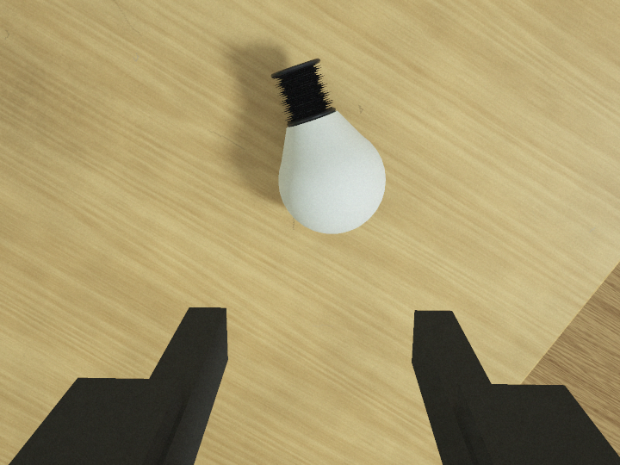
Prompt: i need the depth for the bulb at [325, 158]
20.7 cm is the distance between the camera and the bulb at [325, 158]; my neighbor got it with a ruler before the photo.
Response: 20.7 cm

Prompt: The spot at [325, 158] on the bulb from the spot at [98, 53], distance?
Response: roughly 10.5 cm

